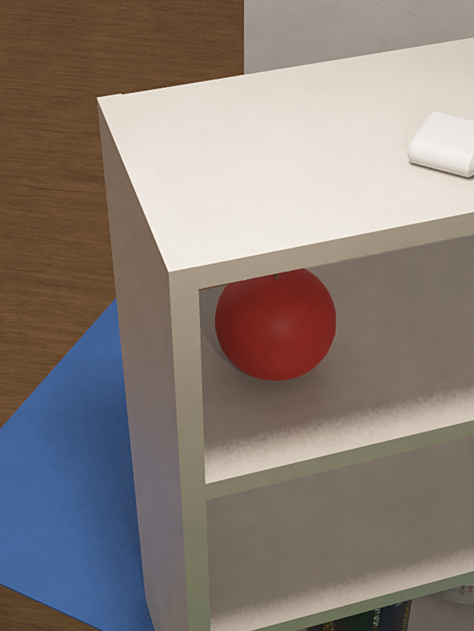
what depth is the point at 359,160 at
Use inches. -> 25
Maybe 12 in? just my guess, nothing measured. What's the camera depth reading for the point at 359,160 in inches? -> 25
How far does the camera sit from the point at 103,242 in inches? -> 95
